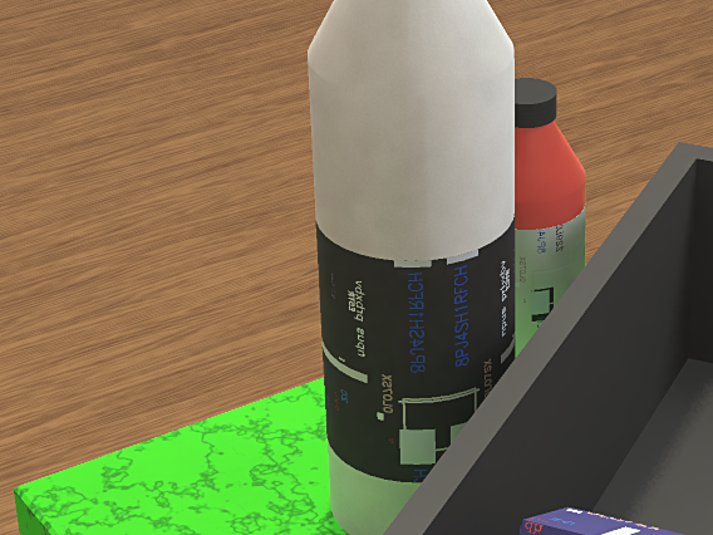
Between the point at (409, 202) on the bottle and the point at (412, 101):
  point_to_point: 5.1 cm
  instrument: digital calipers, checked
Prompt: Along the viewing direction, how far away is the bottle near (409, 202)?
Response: 102 cm.

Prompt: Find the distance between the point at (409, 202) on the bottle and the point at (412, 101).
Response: 5.1 cm.

